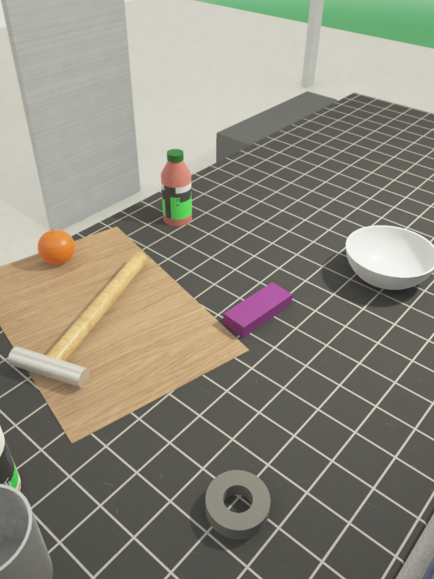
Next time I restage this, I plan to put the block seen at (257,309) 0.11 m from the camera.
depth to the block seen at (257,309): 0.815 m.
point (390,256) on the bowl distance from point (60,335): 0.566 m.
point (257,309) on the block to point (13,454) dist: 0.384 m.
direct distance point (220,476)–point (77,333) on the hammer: 0.299 m.
